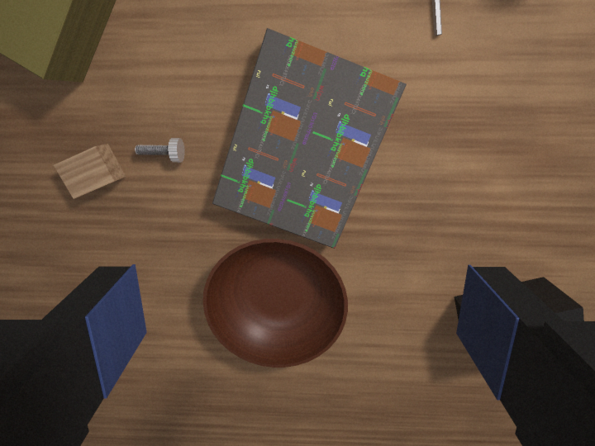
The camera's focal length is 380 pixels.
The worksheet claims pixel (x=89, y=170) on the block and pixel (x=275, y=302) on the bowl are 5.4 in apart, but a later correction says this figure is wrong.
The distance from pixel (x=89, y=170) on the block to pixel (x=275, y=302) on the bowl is 7.5 in.
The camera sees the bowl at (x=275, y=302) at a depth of 13.8 in.
